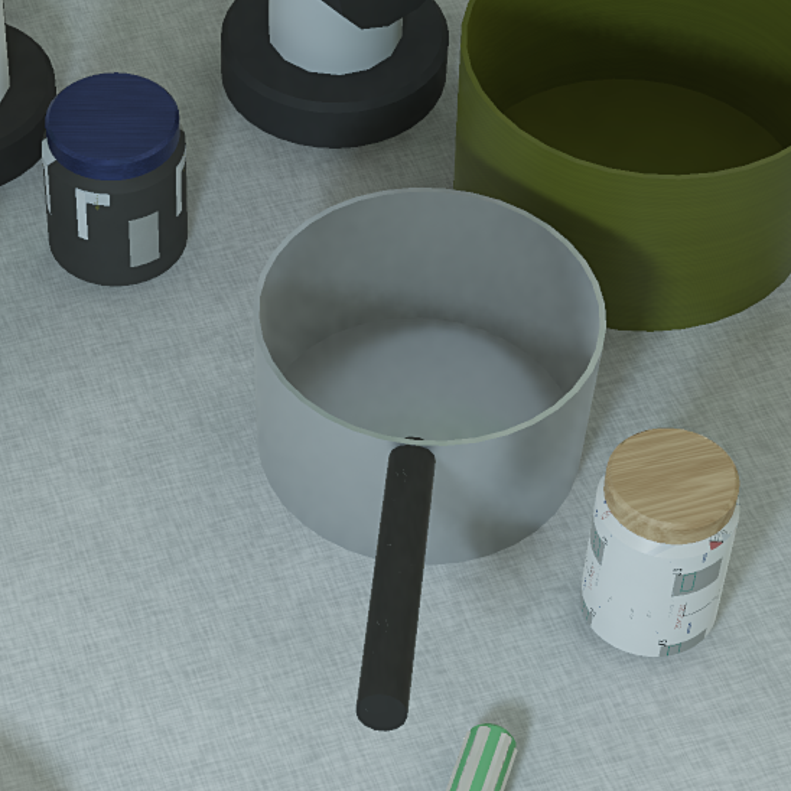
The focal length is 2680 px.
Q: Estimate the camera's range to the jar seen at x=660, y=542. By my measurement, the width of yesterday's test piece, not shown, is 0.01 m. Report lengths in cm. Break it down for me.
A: Physical size ≈ 6.3 cm
Edges: (590, 530), (729, 553)
Size in pixels = √((729 − 590)² + (553 − 530)²) = 141 px
Depth = focal length × physical size / size in pixels = 2680 × 6.3 / 141 = 119.7 cm
